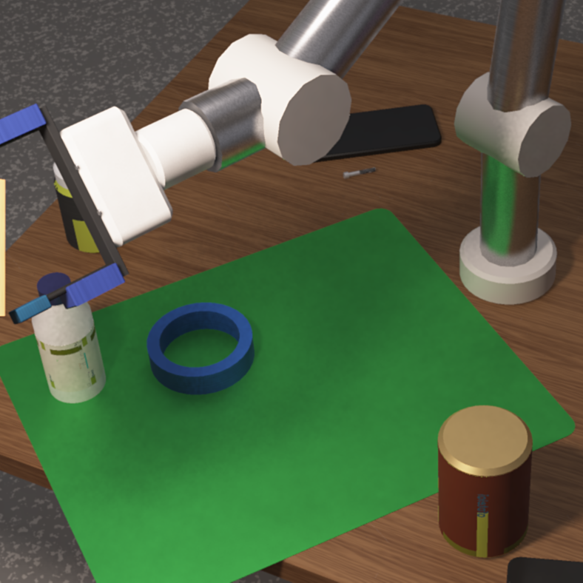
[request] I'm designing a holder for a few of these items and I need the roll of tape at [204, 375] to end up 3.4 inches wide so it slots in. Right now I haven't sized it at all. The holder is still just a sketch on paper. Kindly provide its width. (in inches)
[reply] Approx. 3.8 inches.
